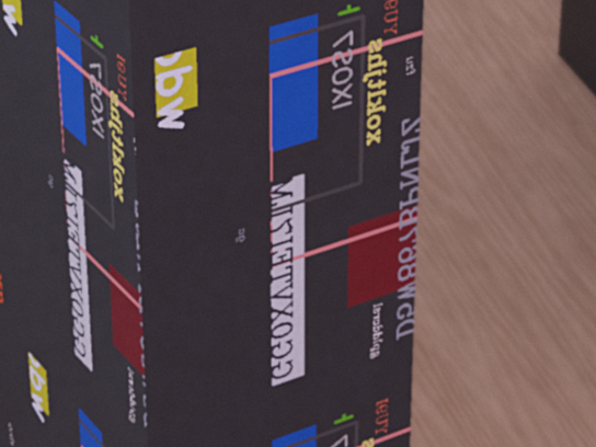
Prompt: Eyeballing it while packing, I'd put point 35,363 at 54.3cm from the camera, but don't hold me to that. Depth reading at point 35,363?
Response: Roughly 41.8cm.

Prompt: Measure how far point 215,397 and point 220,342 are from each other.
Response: Roughly 1.1cm.

